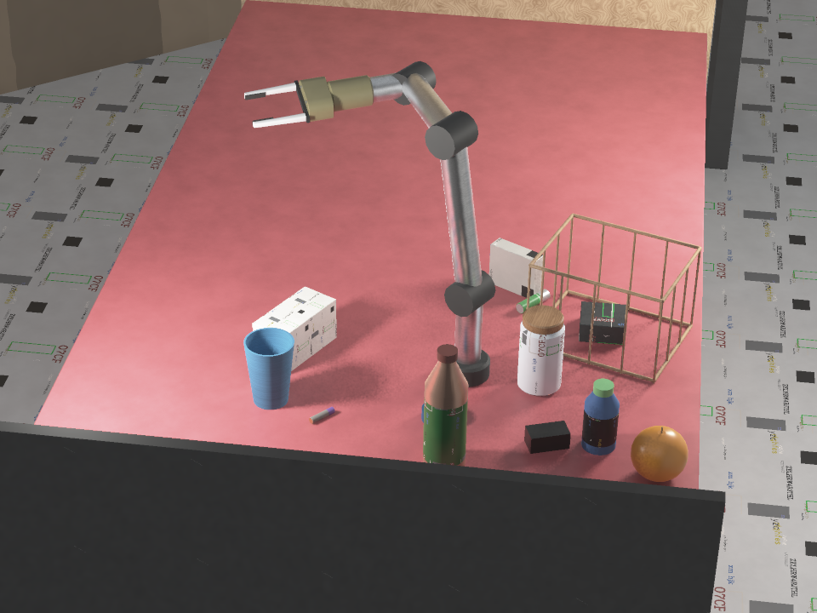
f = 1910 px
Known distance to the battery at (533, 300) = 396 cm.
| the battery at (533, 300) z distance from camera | 396 cm |
